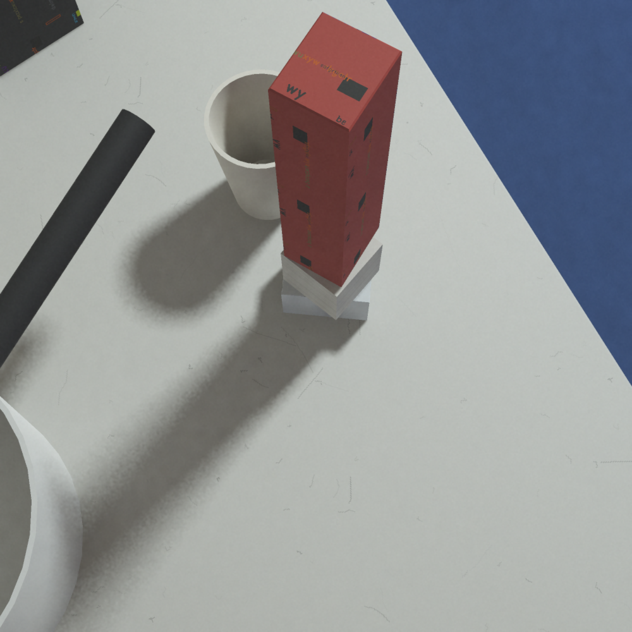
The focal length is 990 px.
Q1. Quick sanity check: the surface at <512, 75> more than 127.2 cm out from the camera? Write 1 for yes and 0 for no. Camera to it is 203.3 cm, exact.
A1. 1

